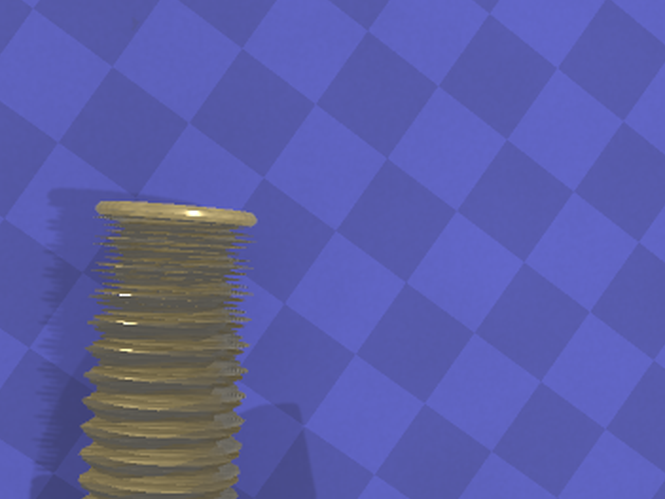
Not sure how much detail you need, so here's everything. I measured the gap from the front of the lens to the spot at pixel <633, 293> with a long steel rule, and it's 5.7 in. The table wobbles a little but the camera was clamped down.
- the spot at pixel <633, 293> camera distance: 5.7 in
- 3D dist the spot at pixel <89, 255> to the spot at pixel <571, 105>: 2.7 in
